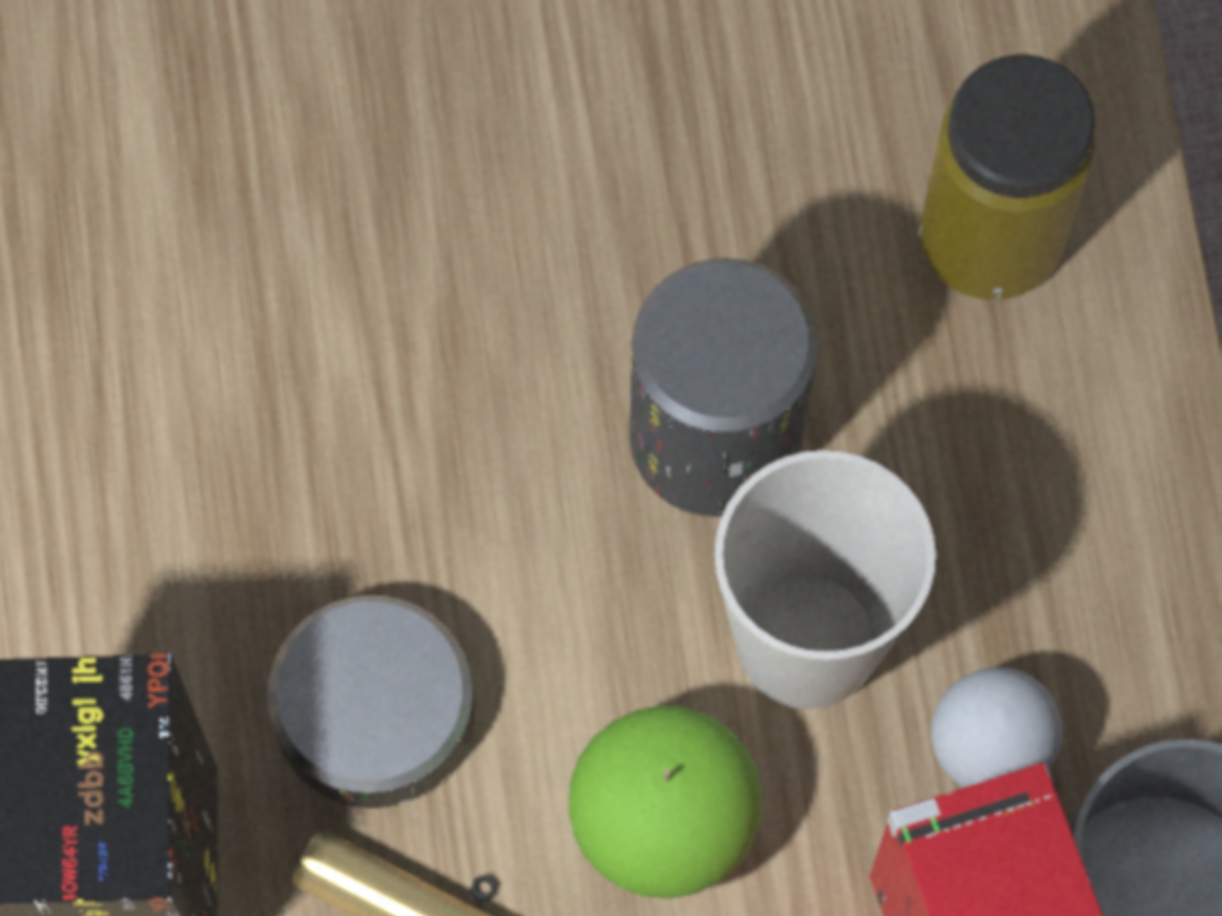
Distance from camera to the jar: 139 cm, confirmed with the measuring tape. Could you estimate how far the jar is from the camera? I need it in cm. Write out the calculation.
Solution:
Distance from the camera = 139.0 cm (given)
There's nothing to calculate: the depth is 139.0 cm.
